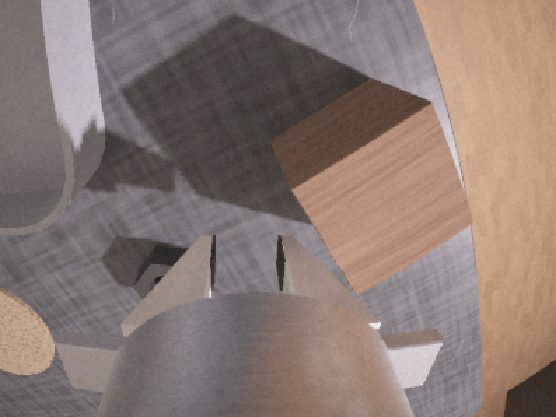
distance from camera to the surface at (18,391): 23.9 cm
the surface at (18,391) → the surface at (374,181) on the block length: 30.9 cm
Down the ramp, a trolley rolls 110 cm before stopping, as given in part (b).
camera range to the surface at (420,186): 13.3 cm
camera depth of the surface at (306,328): 6.8 cm
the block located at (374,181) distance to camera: 12.9 cm
